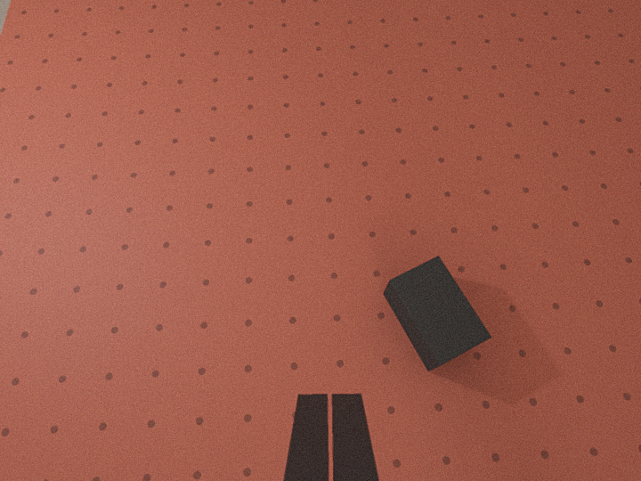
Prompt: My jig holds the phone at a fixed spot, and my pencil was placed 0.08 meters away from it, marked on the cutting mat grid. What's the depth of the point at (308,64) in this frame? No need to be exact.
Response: 0.42 meters

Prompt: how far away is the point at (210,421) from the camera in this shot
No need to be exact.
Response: 0.3 meters

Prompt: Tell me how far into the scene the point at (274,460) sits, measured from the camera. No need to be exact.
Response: 0.29 meters

